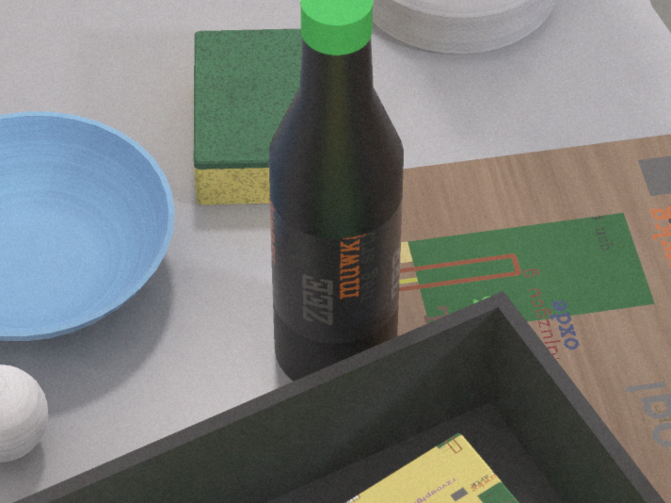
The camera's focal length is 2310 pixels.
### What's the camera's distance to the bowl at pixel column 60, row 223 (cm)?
117.8

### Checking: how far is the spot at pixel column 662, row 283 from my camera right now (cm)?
115.6

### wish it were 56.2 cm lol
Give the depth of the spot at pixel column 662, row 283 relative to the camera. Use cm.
115.6

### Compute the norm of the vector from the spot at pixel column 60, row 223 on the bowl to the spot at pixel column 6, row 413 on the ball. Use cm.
15.1

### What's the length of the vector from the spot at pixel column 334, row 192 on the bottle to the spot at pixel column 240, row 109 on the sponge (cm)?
19.8

